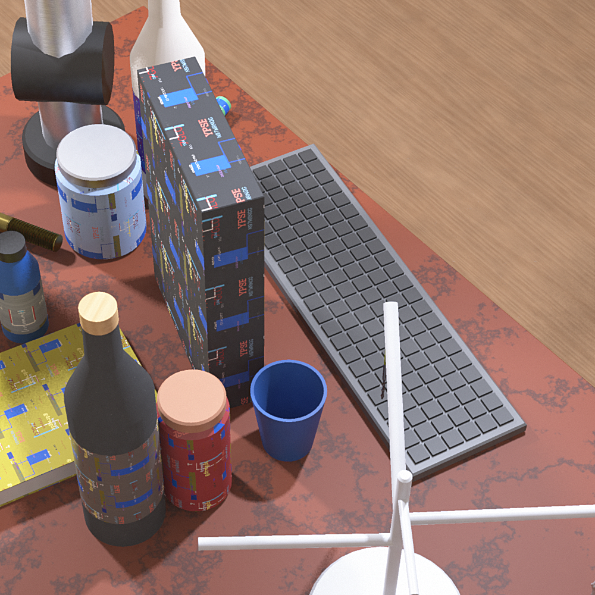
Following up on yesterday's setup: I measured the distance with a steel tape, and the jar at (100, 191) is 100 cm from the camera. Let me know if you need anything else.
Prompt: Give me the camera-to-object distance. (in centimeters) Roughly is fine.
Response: 100

